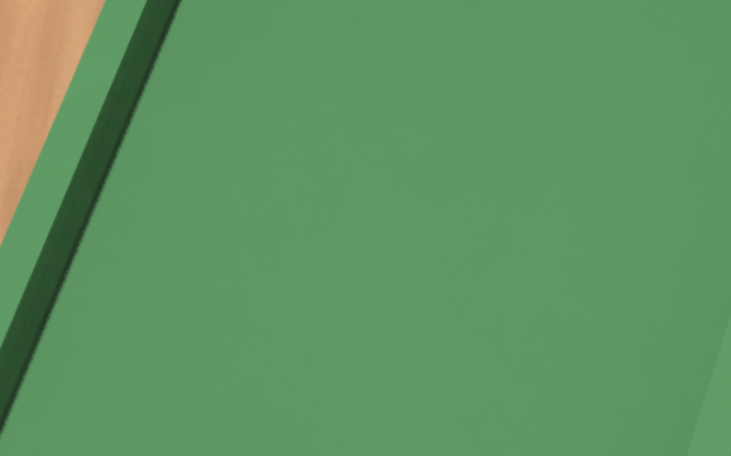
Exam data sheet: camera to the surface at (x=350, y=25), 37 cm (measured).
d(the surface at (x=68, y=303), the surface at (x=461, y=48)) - 5.4 cm
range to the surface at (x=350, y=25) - 37 cm
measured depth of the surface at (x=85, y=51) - 35.6 cm
